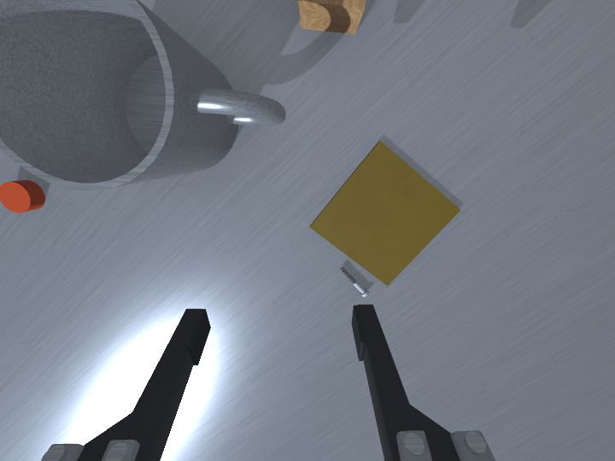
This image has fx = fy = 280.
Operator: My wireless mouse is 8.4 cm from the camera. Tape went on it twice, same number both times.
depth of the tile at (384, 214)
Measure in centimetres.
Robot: 20.4 cm
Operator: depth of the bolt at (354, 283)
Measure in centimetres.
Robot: 21.8 cm
